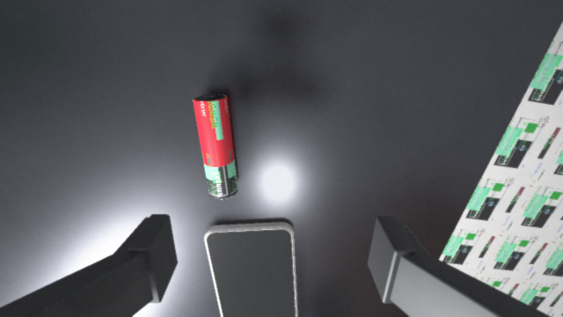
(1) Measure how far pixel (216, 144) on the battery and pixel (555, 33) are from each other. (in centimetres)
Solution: 22.3
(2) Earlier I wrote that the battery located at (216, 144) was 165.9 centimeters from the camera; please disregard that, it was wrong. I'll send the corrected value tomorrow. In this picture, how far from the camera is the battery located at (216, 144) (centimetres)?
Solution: 18
